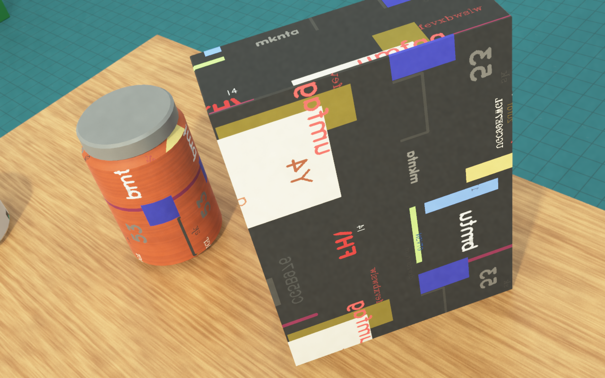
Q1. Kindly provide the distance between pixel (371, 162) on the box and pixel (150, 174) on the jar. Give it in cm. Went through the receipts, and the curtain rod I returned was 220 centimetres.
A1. 18.9 centimetres

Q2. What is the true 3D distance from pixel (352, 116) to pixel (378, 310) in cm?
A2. 16 centimetres

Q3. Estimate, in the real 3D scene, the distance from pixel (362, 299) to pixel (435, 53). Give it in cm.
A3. 17.7 centimetres

